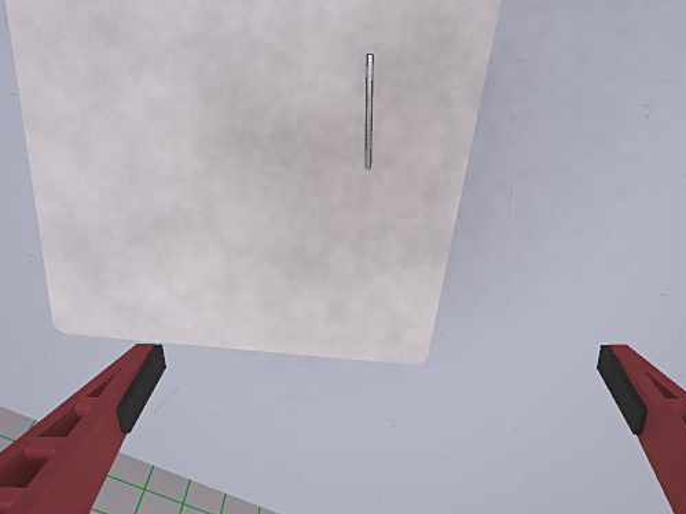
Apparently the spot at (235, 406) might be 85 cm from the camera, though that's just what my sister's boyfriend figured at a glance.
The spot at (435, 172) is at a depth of 41 cm.
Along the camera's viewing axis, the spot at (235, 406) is 50 cm out.
